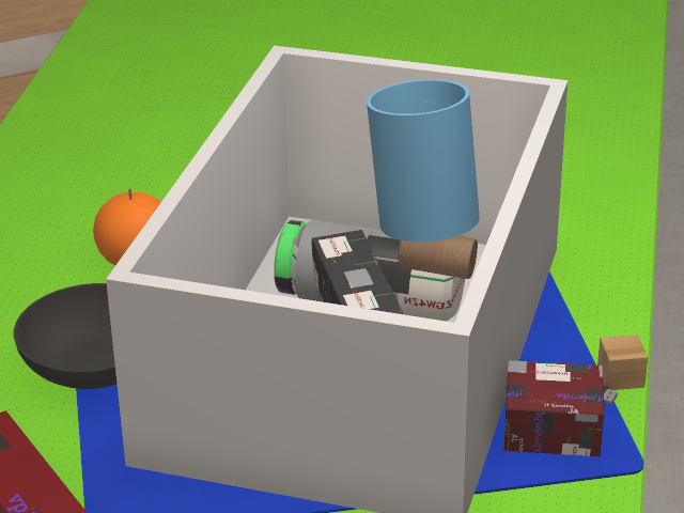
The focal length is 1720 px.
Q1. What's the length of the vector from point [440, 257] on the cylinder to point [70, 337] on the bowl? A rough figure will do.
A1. 32 cm.

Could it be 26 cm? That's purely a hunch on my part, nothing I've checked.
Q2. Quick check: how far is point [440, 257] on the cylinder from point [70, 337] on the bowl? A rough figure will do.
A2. 32 cm.

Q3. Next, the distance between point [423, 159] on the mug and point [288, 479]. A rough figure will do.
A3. 27 cm.

